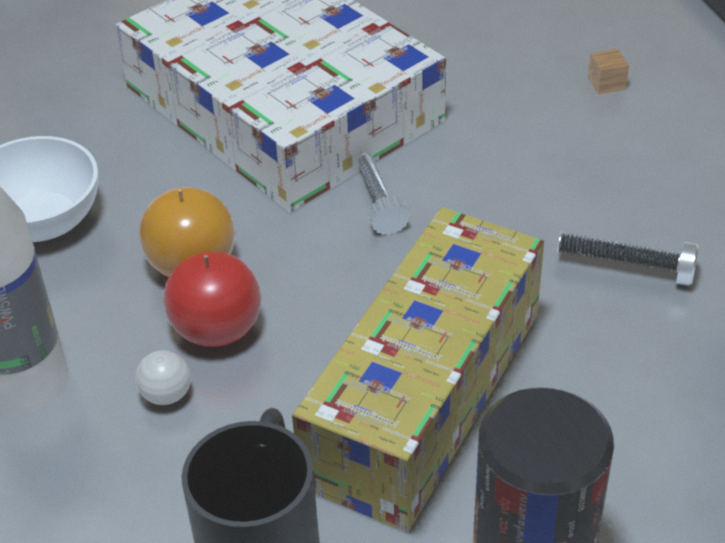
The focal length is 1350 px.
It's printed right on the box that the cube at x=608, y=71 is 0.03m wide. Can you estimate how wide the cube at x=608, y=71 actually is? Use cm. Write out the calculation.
Real size = 3.0 cm (your figure)
So the width is 3.0 cm.
